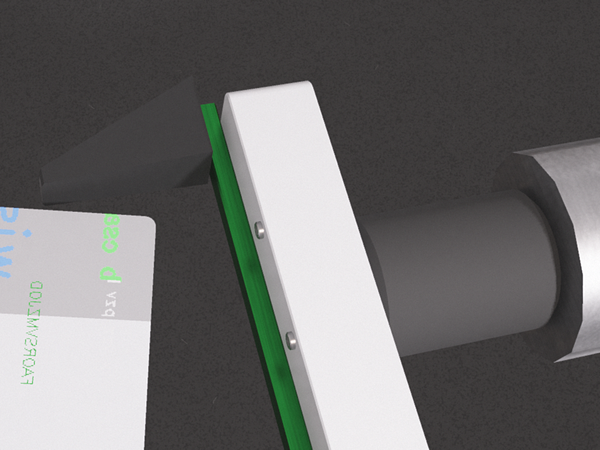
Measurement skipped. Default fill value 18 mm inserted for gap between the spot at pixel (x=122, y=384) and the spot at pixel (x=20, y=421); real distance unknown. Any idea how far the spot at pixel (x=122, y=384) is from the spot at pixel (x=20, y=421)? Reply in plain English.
approx 29 mm
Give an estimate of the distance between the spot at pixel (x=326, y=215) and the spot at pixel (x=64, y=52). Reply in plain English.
Around 1280 mm.
